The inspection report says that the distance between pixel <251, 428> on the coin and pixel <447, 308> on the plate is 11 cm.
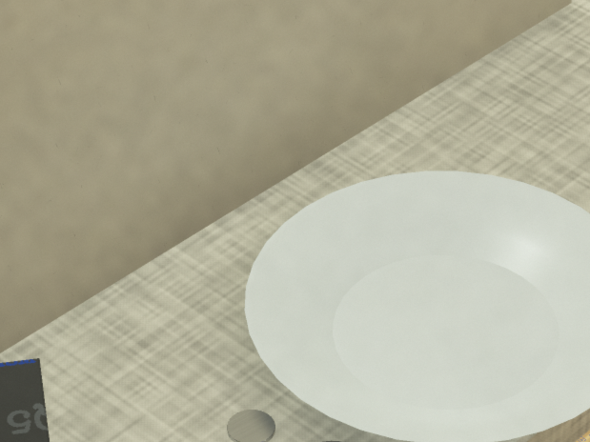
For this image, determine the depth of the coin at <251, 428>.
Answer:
98.9 cm
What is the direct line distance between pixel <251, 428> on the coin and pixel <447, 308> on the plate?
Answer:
11 cm
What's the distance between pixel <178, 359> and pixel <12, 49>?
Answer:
16.2 cm
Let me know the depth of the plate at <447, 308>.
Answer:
104 cm
